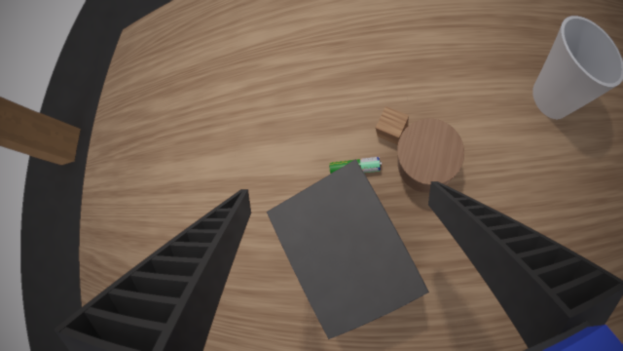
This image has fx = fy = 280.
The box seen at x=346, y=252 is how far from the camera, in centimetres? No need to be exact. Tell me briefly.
The box seen at x=346, y=252 sits 18 cm from the camera.

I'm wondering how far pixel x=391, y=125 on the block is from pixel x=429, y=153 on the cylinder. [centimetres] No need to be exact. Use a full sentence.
In the real scene, pixel x=429, y=153 on the cylinder and pixel x=391, y=125 on the block are separated by 5 cm, point to point.

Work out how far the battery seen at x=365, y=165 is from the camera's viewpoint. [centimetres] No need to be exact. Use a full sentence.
The distance between the lens and the battery seen at x=365, y=165 is 27 cm.

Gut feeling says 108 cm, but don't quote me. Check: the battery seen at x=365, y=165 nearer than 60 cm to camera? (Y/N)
Y

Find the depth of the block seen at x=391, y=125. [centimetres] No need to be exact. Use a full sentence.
The camera depth at the block seen at x=391, y=125 is 26 cm.

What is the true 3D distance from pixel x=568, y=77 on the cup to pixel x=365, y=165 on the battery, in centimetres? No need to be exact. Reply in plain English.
Straight-line distance, pixel x=568, y=77 on the cup to pixel x=365, y=165 on the battery: 21 cm.

